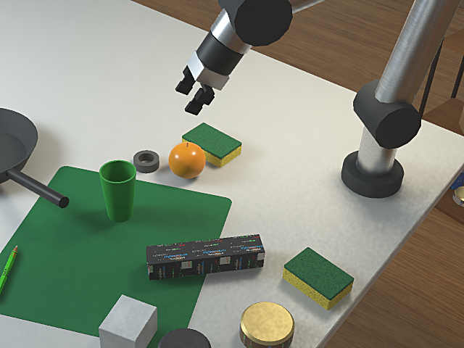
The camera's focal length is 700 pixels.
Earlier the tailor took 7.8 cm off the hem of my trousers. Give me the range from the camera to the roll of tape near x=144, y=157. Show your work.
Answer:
Real size ≈ 5.0 cm
Endpoints: (133, 161), (159, 161)
Size in the image = 159 - 133 = 26 px
Distance = focal length · real size / size in the image = 700 · 5.0 / 26 = 134.6 cm
